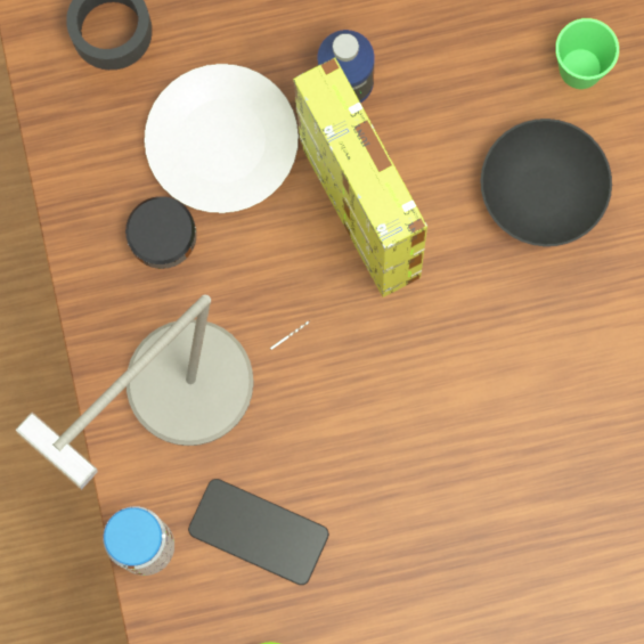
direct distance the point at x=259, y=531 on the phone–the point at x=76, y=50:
0.64 m
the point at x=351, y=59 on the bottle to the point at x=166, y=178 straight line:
0.28 m
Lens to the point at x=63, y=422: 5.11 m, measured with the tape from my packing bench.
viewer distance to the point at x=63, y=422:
5.11 m
